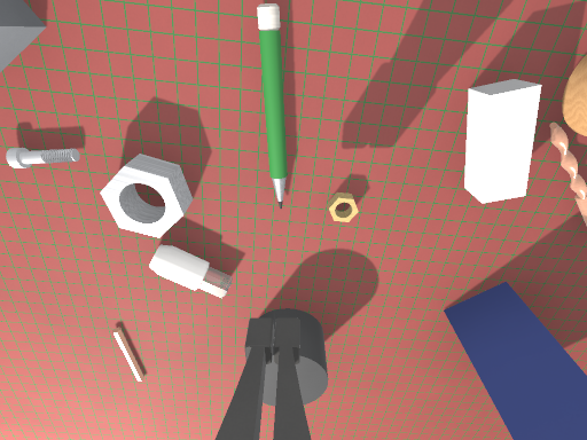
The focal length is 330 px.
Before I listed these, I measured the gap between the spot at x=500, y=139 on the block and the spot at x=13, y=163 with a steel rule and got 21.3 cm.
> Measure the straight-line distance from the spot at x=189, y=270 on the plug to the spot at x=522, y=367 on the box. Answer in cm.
I get 17.1 cm.
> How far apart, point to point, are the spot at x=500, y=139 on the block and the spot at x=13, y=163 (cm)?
I get 21.3 cm.
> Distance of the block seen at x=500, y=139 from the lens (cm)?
It's 13.7 cm away.
